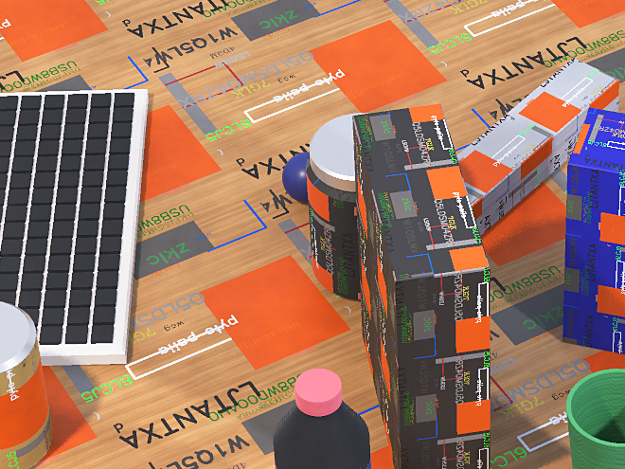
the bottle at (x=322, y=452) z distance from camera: 1.7 m
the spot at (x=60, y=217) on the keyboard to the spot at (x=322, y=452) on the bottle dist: 0.42 m
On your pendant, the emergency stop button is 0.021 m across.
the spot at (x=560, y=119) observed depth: 2.06 m
